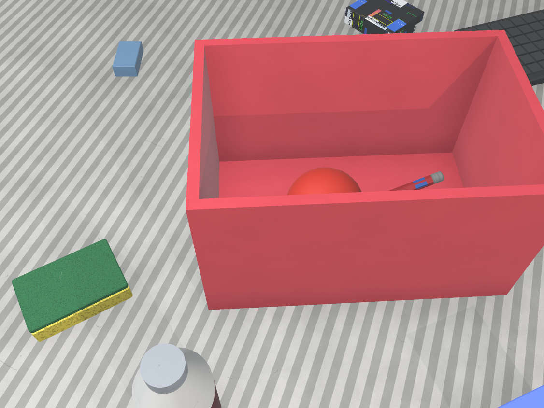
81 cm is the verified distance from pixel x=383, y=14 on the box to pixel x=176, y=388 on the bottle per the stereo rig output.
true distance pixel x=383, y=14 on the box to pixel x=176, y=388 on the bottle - 81 cm
